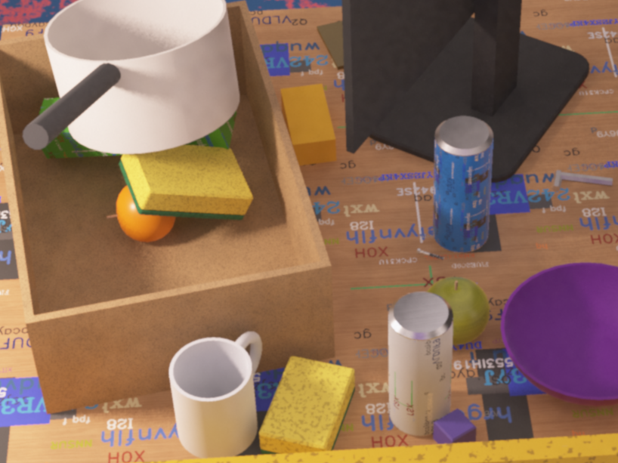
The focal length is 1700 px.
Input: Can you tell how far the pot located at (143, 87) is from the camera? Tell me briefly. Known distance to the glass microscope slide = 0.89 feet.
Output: The camera is 5 feet from the pot located at (143, 87).
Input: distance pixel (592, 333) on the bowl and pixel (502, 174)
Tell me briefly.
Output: 0.7 feet or so.
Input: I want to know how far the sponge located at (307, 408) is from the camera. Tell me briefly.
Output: Close to 4.8 feet.
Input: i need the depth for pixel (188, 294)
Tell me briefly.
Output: 4.7 feet.
